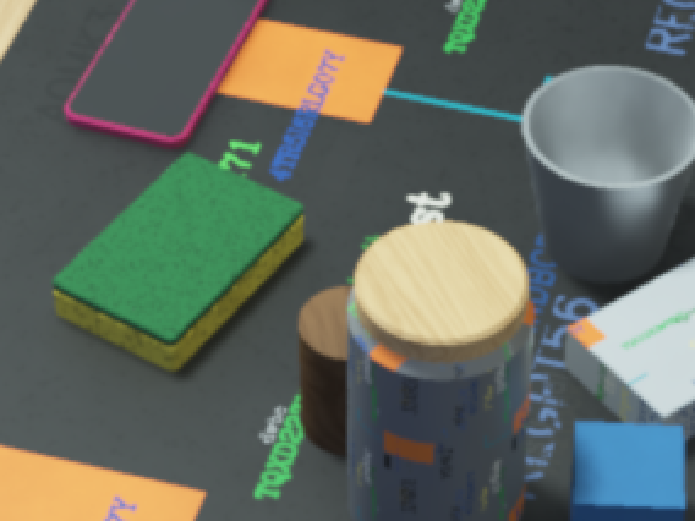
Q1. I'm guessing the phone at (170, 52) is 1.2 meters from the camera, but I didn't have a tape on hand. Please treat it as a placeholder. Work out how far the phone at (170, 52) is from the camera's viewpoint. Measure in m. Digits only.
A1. 1.57

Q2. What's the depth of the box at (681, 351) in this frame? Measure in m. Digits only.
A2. 1.39

